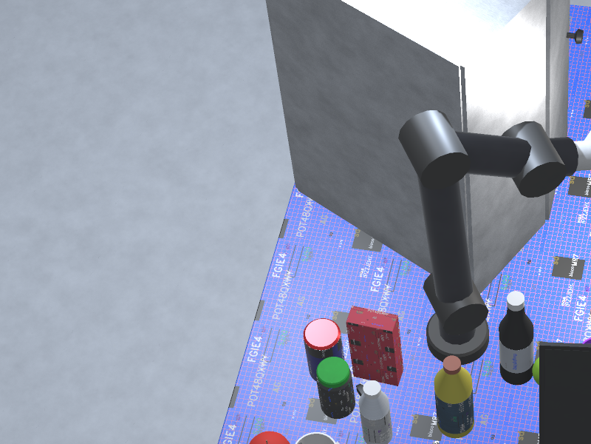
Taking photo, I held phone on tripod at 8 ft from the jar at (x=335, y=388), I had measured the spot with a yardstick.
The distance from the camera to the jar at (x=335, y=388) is 8 ft.
